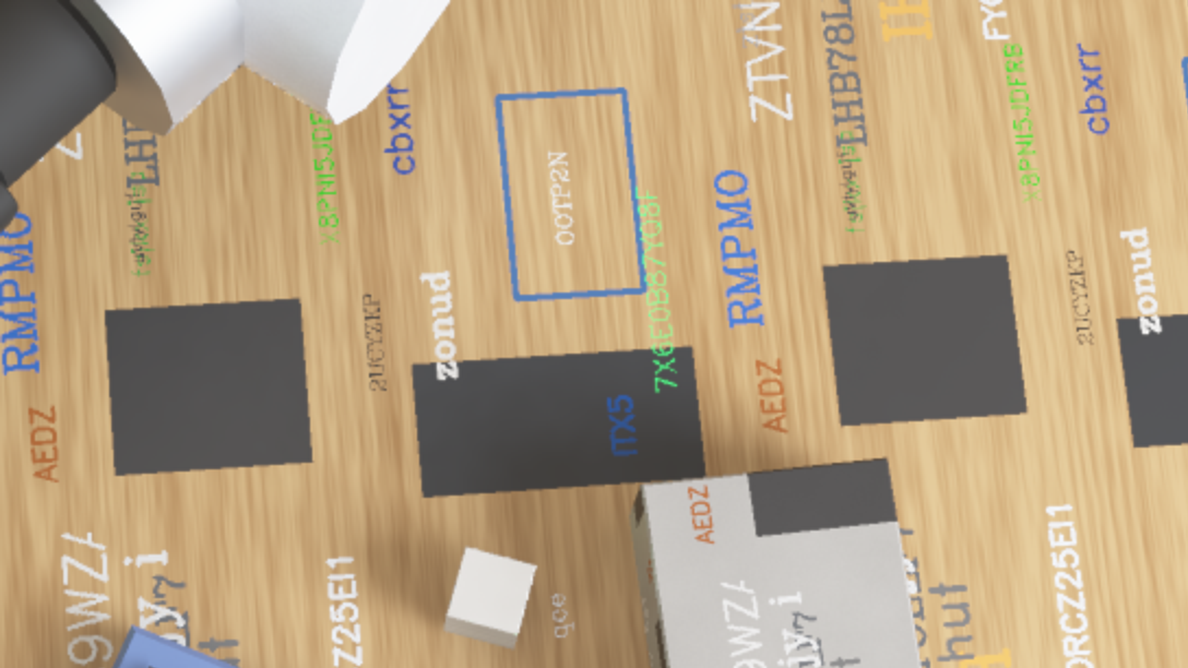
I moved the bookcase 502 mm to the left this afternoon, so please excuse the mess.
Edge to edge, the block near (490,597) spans 19 mm.
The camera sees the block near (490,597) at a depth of 903 mm.
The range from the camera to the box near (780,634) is 893 mm.
